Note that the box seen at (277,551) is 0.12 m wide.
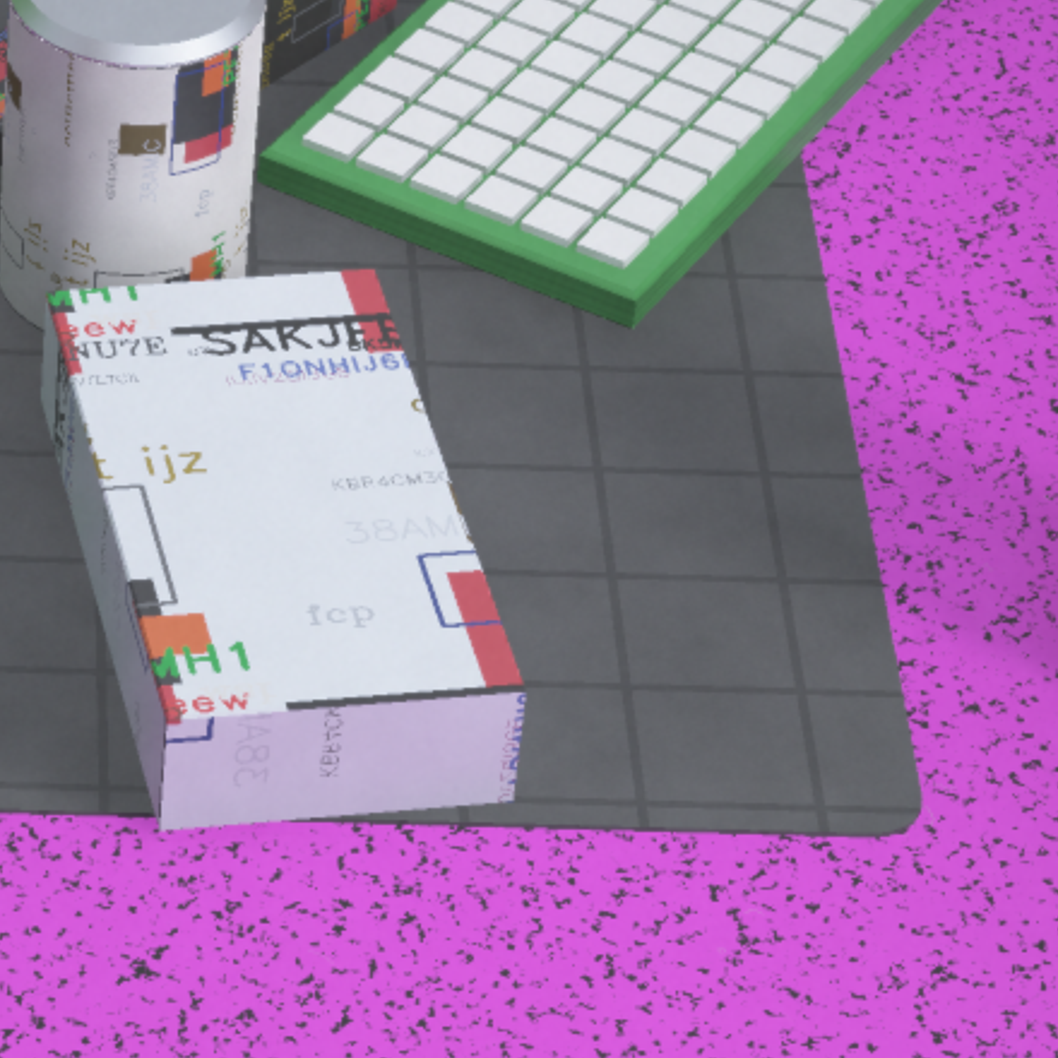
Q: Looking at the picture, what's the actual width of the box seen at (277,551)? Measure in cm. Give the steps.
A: Physical size = 12.0 cm (as stated)
No estimate is needed, so the answer is 12.0 cm.
